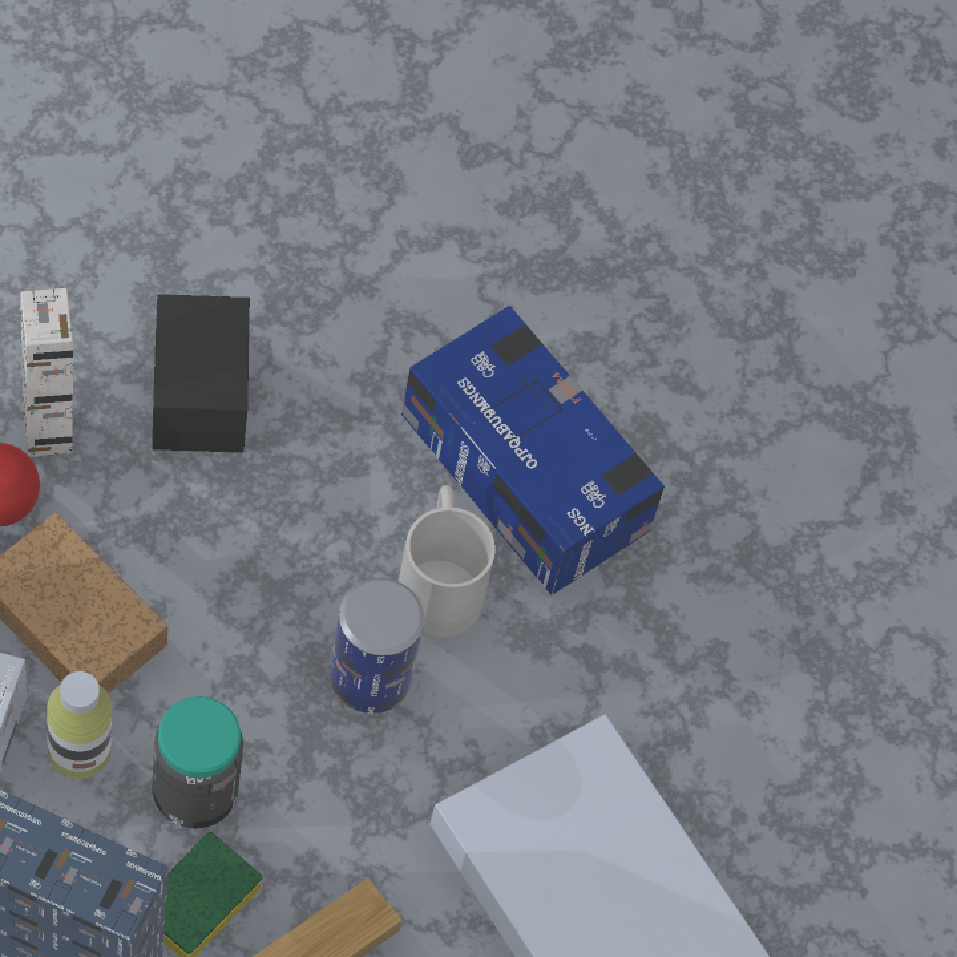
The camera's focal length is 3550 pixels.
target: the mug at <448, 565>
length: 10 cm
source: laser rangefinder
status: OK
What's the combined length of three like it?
That comes to 30 cm.
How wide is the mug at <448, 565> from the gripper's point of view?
7 cm wide.
